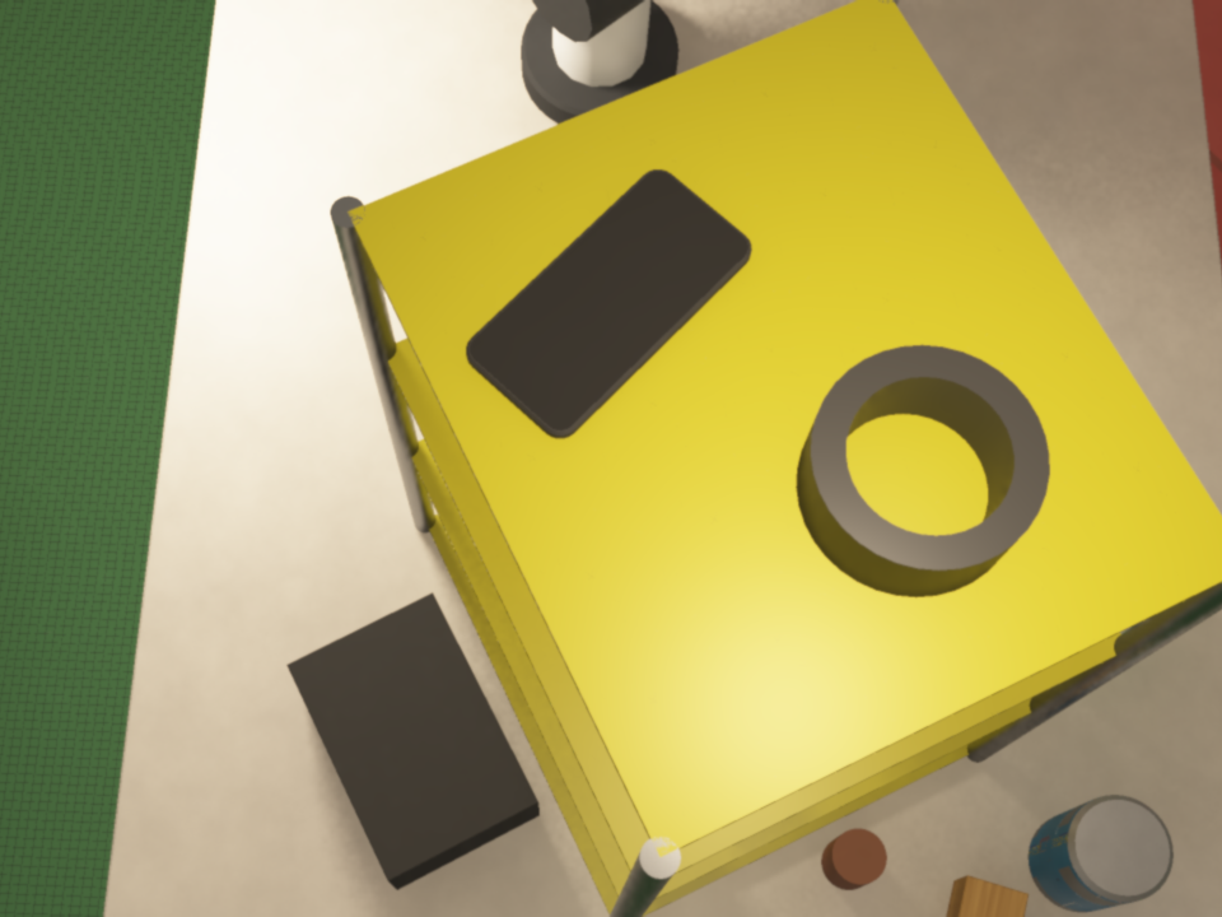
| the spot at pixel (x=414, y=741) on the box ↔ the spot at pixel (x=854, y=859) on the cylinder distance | 13.2 inches |
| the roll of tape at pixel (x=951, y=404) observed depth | 30.4 inches |
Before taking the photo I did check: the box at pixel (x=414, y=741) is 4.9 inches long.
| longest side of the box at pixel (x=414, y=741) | 4.9 inches |
